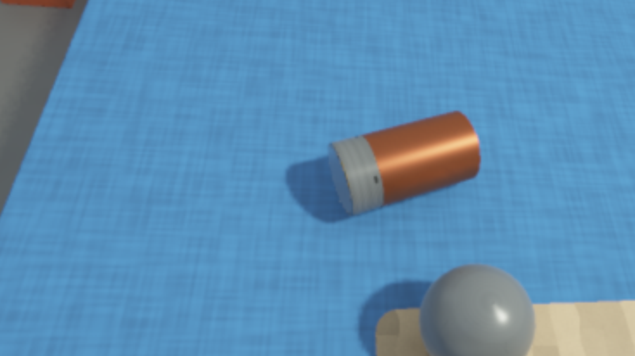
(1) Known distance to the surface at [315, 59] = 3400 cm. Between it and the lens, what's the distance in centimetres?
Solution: 3400 cm can't be right. It looks like about 28.1 cm.
